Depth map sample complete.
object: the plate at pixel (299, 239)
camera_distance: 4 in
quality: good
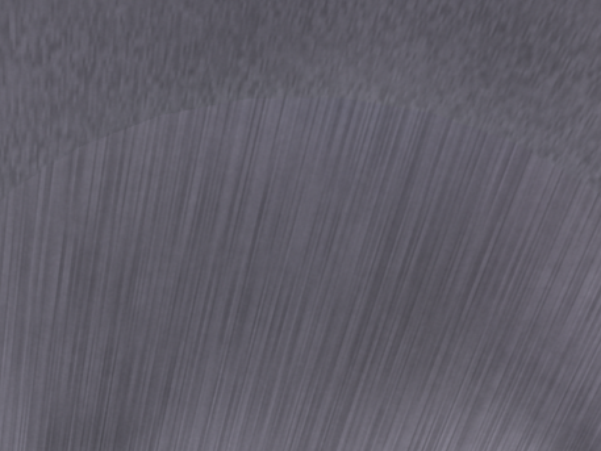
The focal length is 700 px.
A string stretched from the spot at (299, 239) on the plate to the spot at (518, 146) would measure 1.3 in.
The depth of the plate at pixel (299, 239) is 4 in.
